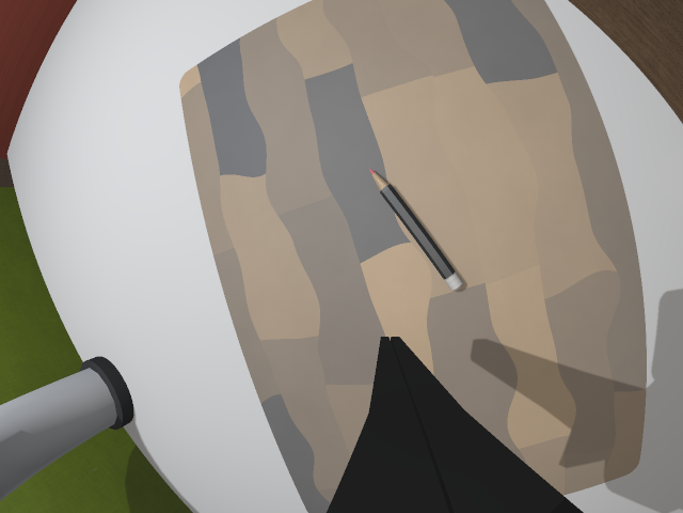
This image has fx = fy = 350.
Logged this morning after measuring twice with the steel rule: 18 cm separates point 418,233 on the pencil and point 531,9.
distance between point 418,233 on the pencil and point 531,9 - 18 cm
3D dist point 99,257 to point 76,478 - 32 cm
